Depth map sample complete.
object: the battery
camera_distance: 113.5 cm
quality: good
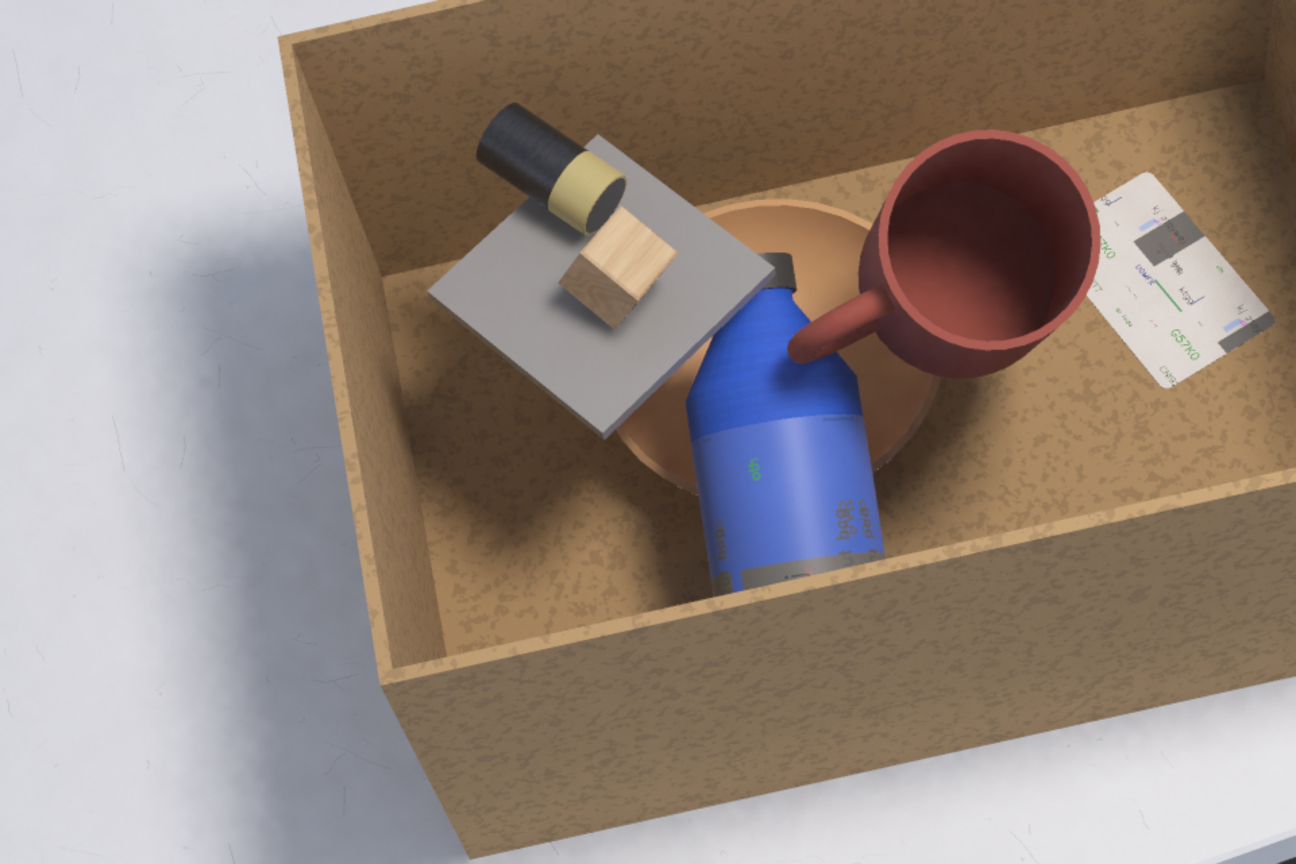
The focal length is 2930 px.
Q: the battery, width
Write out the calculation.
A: Distance ≈ 113.5 cm, as given
Endpoints: (531, 197), (570, 139)
Apparent span = √((570 − 531)² + (197 − 139)²) = 70 px
True span = distance × apparent span / focal length = 113.5 × 70 / 2930 = 2.7 cm
